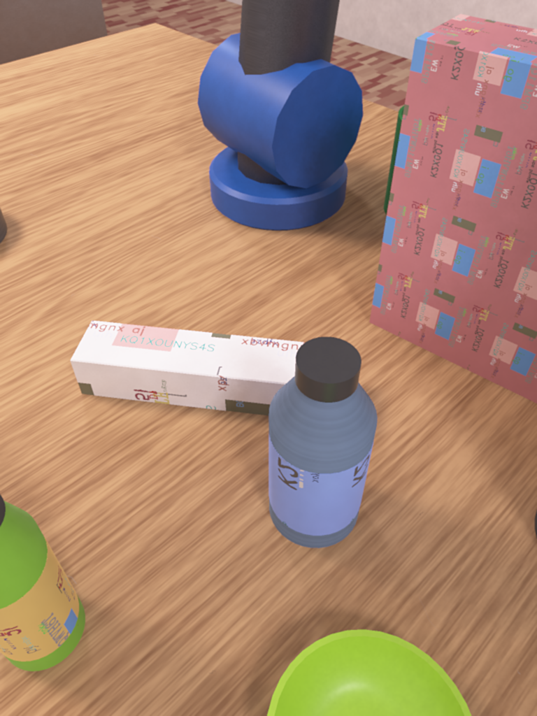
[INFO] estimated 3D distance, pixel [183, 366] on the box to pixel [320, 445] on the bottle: 5.8 in
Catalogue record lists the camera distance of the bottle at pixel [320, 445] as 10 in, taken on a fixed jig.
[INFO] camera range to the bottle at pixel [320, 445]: 10 in
